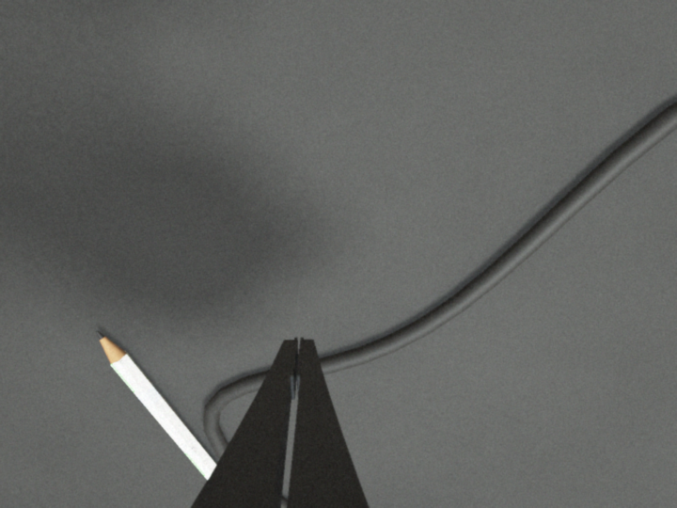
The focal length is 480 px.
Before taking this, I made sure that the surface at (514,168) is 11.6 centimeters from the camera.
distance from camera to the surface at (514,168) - 11.6 centimeters
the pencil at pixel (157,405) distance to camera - 14.5 centimeters
